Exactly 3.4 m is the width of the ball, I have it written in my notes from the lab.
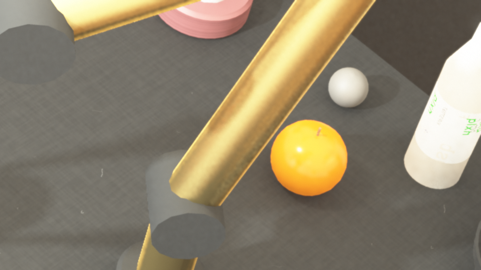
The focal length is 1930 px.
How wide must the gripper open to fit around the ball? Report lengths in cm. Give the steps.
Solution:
3.4 m can't be right, so I'll go by the picture.
Depth ≈ 197.4 cm
Edges: (334, 101), (362, 73)
Apparent size = √((362 − 334)² + (101 − 73)²) = 40 px
True size = depth × apparent size / focal length = 197.4 × 40 / 1930 = 4.1 cm
